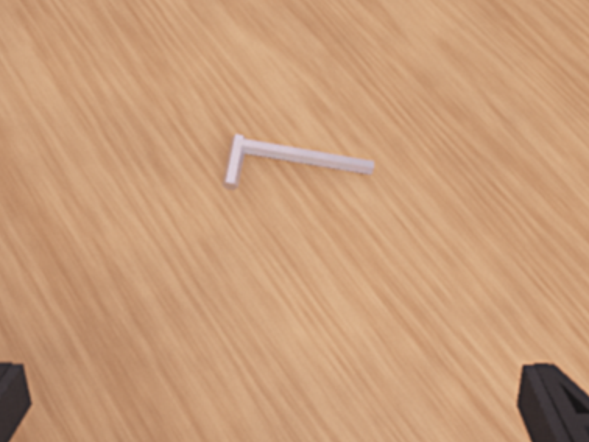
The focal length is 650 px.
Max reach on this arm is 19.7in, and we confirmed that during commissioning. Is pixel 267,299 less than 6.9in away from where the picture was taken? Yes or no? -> no
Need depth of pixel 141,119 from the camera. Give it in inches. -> 12.1in
